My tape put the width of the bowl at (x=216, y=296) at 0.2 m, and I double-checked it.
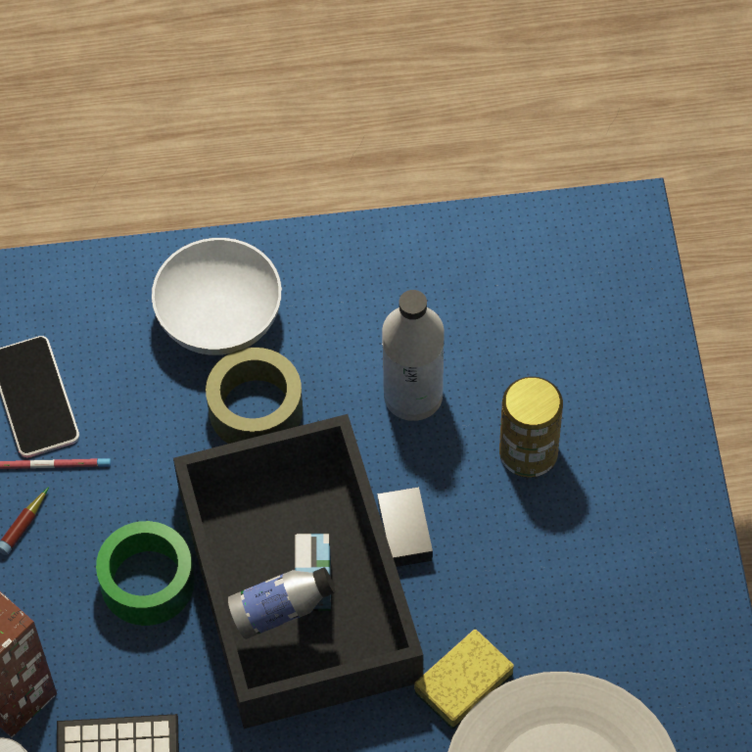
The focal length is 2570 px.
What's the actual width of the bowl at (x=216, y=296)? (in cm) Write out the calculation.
Actual span ≈ 20.0 cm, as given
Answer: 20.0 cm
